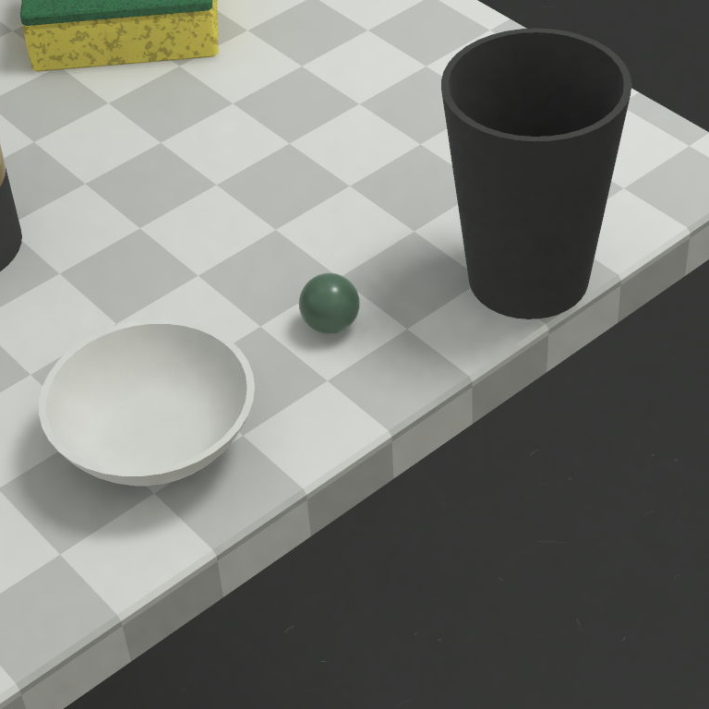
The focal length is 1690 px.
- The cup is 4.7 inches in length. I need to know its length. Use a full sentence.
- The overall length of the cup works out to 4.7 inches.
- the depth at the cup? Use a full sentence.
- The cup is at a depth of 25.8 inches.
